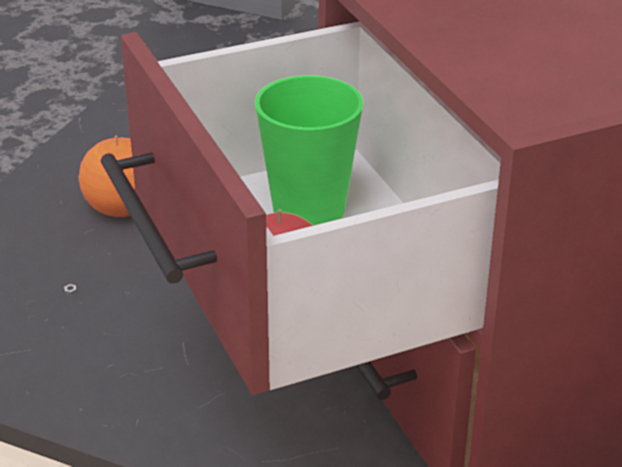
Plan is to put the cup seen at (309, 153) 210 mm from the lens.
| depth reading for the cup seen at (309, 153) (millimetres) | 902 |
